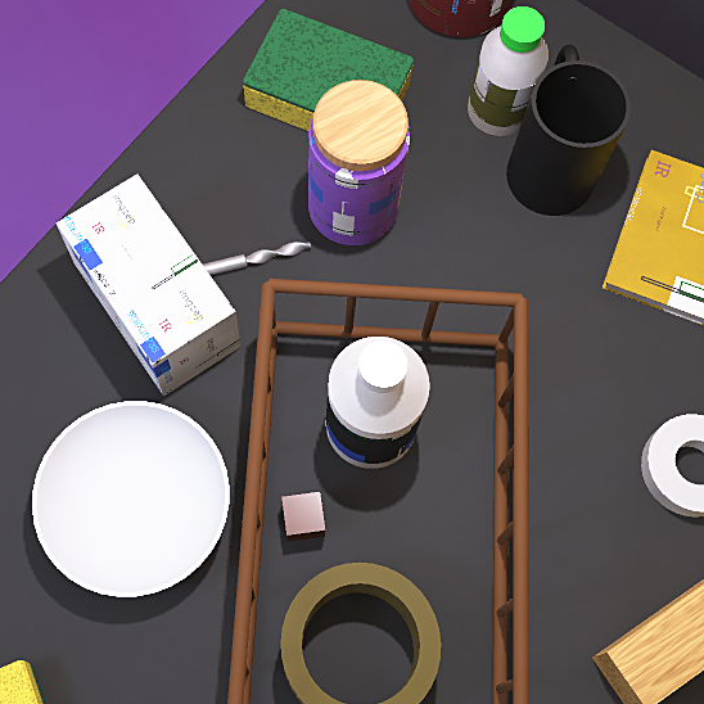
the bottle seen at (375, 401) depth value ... 0.772 m
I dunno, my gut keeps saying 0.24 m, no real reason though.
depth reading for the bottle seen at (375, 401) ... 0.772 m
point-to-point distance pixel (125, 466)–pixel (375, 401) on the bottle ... 0.209 m
